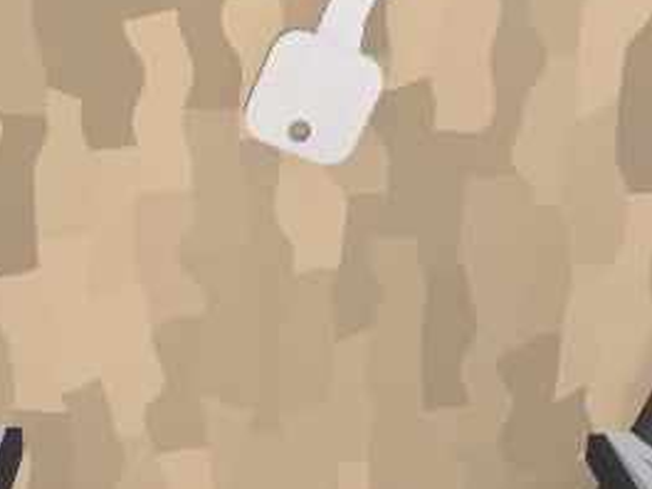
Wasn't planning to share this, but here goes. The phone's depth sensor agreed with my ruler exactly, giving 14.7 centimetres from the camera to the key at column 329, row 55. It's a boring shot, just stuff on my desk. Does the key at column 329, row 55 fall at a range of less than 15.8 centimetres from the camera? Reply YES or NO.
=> YES
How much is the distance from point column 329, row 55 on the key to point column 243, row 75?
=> 1.3 centimetres
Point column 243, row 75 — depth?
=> 14.9 centimetres
